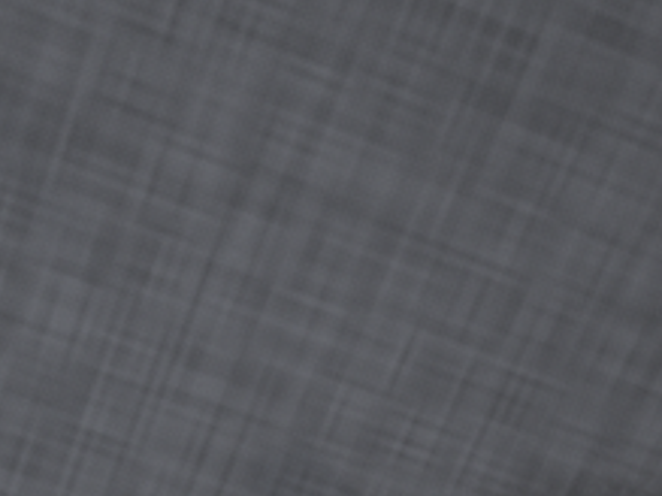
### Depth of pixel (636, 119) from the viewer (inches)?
~7.9 inches

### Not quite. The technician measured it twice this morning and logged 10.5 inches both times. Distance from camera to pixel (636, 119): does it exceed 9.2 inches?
yes

